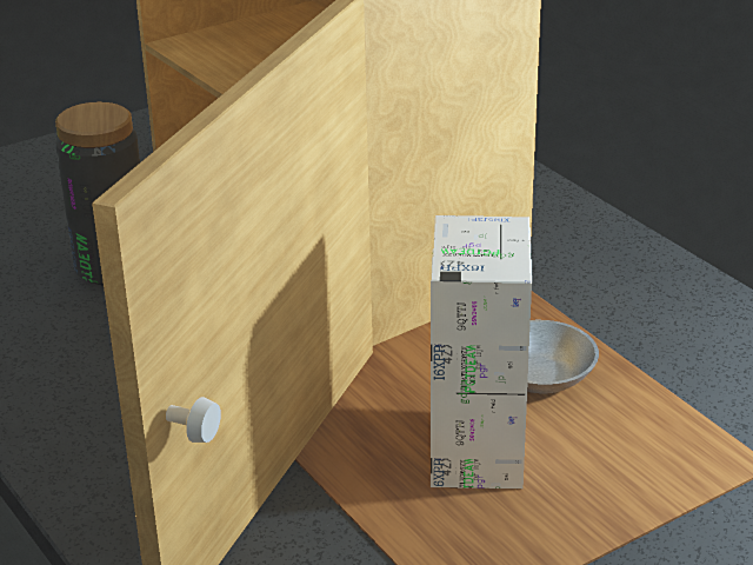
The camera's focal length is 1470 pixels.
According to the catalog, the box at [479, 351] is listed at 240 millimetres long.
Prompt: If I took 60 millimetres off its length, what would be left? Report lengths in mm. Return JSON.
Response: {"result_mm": 180}

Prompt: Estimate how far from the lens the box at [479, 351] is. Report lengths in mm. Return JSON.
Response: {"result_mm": 1231}

